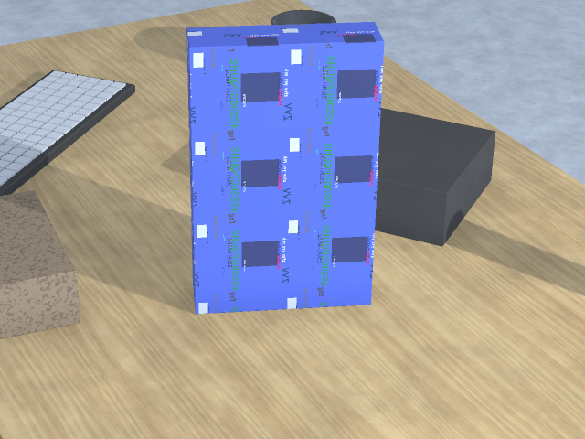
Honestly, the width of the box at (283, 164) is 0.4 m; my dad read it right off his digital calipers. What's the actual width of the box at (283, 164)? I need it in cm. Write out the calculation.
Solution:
Physical size ~ 40.0 cm (as stated)
Answer: 40.0 cm
